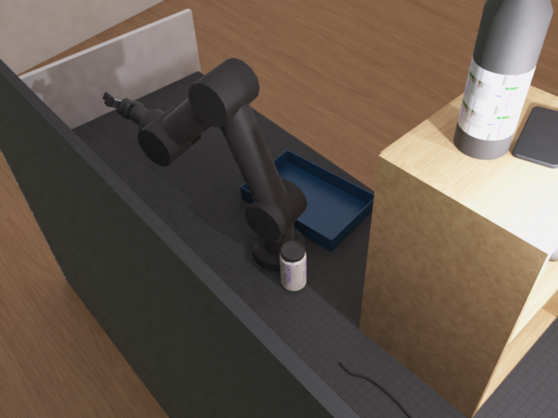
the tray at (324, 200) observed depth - 157.4 centimetres
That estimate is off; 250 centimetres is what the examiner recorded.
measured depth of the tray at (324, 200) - 250 centimetres
